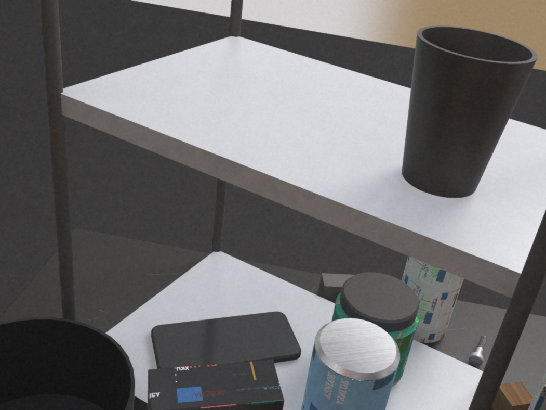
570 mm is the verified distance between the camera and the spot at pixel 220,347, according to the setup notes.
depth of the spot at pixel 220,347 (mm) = 570
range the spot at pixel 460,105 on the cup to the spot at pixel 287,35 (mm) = 3874
